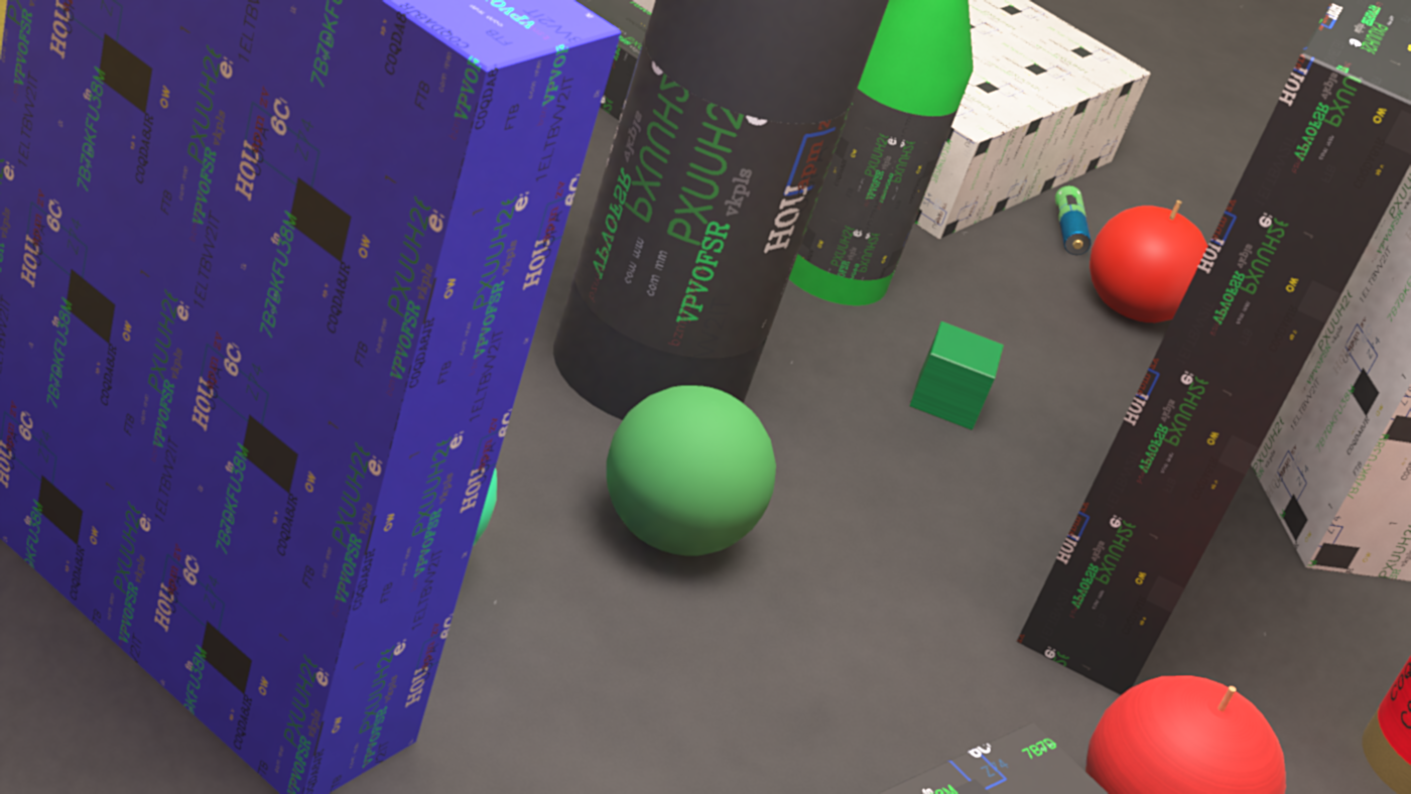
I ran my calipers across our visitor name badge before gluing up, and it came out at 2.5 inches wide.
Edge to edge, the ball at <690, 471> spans 2.5 inches.
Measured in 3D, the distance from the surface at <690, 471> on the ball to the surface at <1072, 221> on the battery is 16.3 inches.
